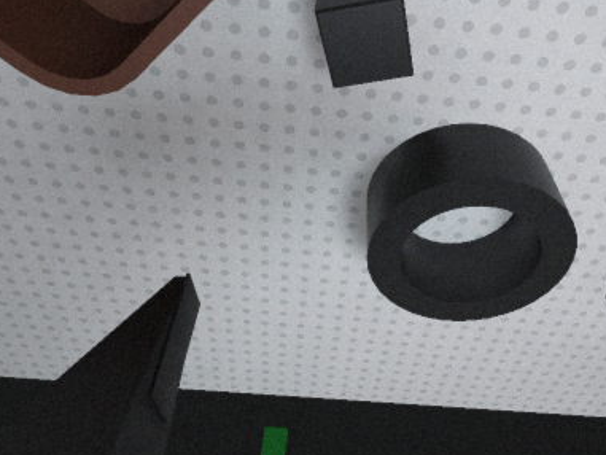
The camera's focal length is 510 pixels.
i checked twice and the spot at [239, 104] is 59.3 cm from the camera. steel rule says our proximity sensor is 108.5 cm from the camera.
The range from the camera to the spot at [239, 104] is 59.3 cm.
